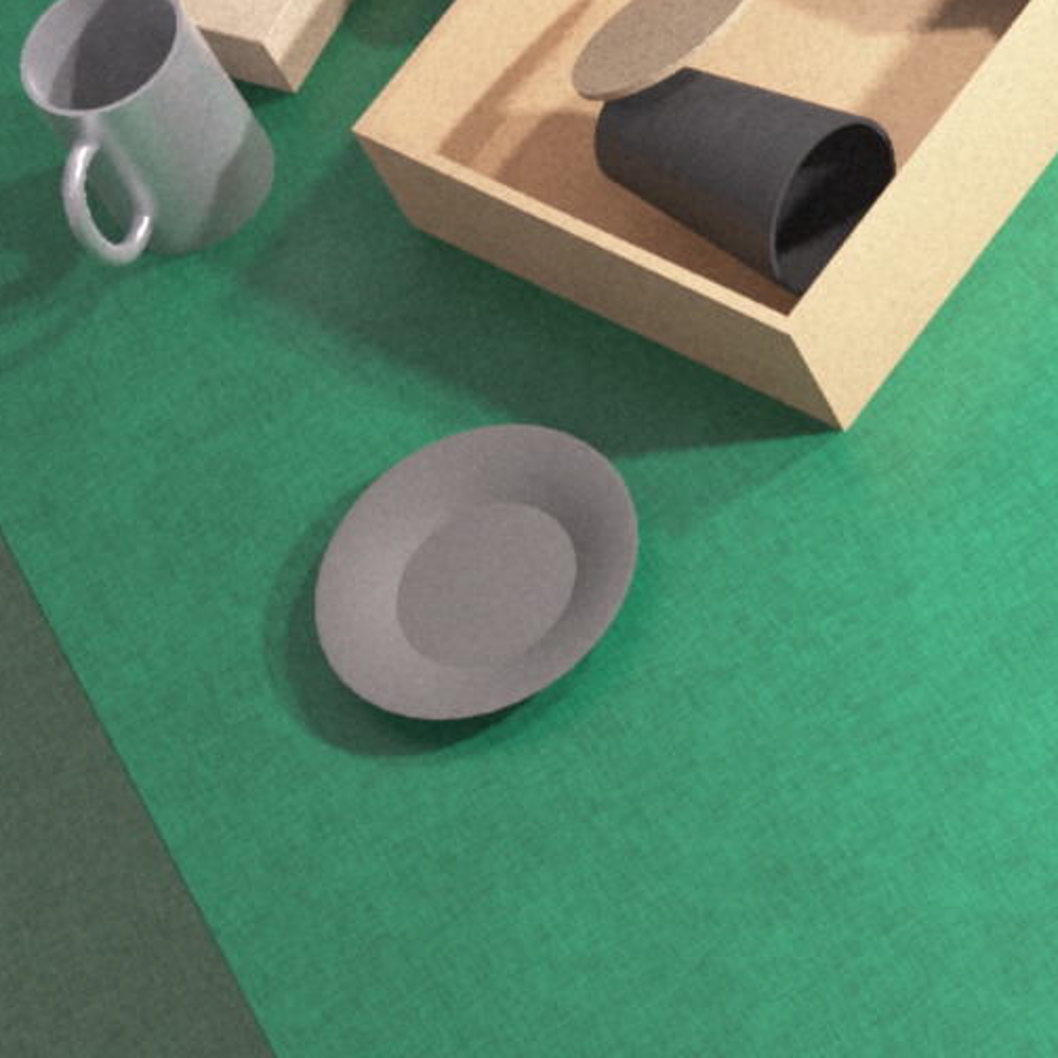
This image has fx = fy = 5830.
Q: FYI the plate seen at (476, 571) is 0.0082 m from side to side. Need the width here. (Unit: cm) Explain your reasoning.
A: 0.0082 m can't be right, so I'll go by the picture.
Distance from the camera ~ 250.9 cm
Edge pixels: (338, 675), (613, 469)
Span in pixels = sqrt((613 - 338)**2 + (675 - 469)**2) = 344 px
True span = distance from the camera * span in pixels / focal length = 250.9 * 344 / 5830 = 14.8 cm
